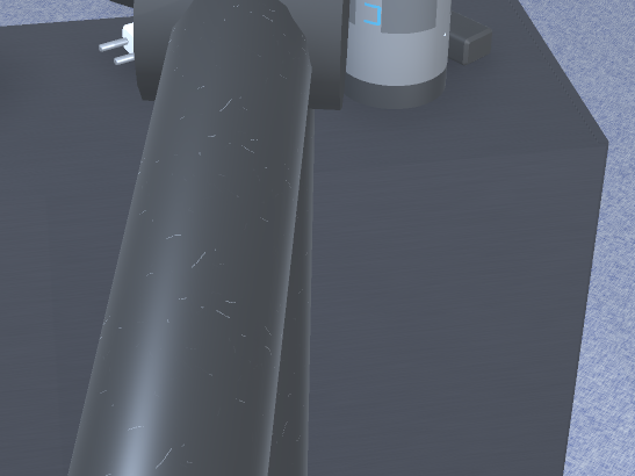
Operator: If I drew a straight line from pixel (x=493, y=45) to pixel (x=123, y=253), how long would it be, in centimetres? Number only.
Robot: 48
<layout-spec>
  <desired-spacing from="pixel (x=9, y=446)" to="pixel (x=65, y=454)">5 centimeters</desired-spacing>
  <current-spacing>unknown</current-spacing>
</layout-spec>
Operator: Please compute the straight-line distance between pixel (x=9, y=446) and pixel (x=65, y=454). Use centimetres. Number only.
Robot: 3
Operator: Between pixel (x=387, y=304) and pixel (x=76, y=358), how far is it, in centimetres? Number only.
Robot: 18
